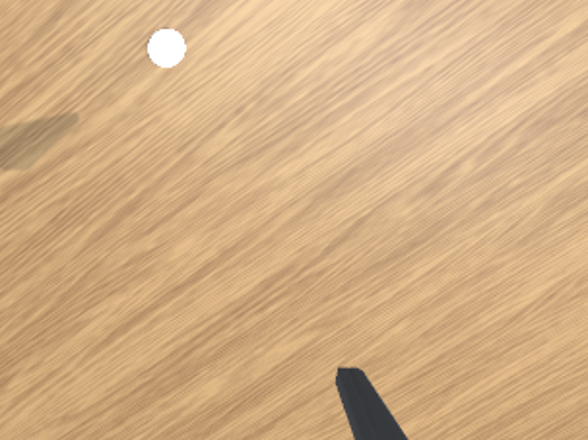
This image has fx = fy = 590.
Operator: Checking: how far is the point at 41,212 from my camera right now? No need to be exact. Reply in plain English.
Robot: The depth of the point at 41,212 is 0.39m.
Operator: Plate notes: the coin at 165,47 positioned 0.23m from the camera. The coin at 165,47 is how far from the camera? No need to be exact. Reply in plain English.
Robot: The coin at 165,47 sits 0.23m from the camera.
